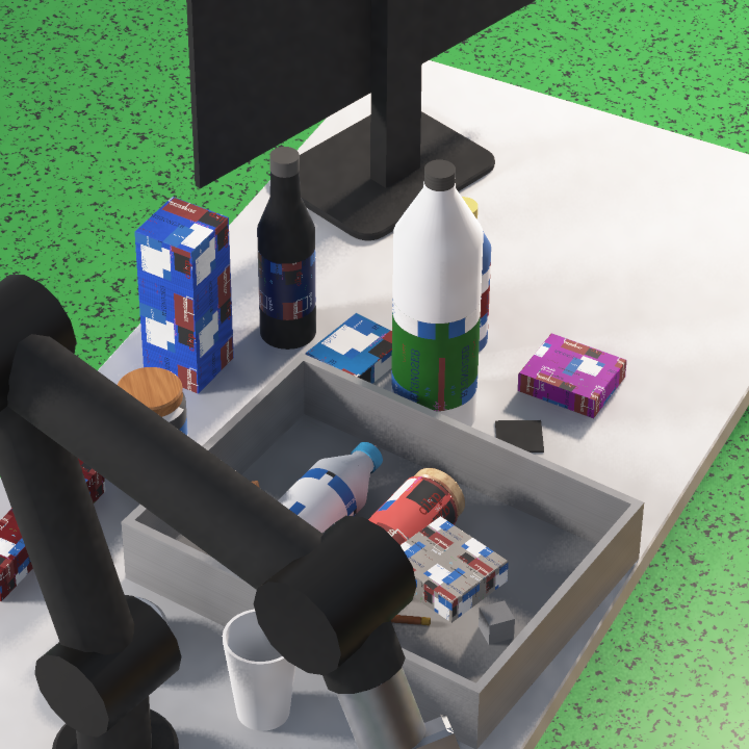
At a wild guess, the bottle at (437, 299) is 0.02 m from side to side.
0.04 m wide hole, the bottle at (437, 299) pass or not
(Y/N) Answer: N
